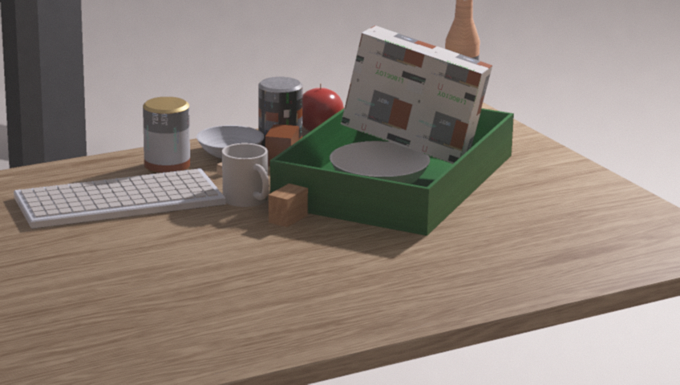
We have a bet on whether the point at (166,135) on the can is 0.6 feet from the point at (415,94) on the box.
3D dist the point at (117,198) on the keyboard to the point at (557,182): 2.3 feet
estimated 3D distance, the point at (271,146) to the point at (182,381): 2.5 feet
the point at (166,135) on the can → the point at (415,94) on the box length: 1.3 feet
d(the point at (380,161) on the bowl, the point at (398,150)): 0.1 feet
